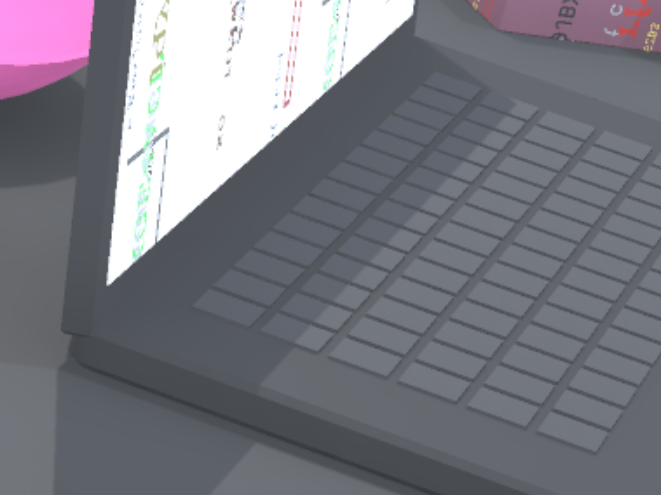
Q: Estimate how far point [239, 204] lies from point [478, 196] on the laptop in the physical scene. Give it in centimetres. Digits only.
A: 9
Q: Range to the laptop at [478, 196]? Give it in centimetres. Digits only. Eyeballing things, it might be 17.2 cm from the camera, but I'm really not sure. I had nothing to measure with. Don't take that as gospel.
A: 123.6
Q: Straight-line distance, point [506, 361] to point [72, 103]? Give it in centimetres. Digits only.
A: 19.9
